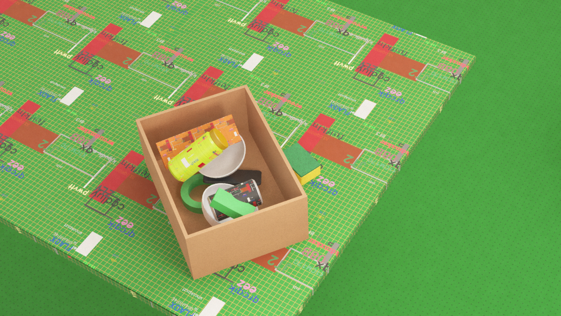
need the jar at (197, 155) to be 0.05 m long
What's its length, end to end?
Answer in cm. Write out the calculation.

Distance ≈ 229.2 cm
Edge pixels: (172, 174), (223, 135)
Size in pixels = √((223 − 172)² + (174 − 135)²) = 64 px
Focal length ≈ 950 px
True size = distance × size in pixels / focal length = 229.2 × 64 / 950 = 15.4 cm
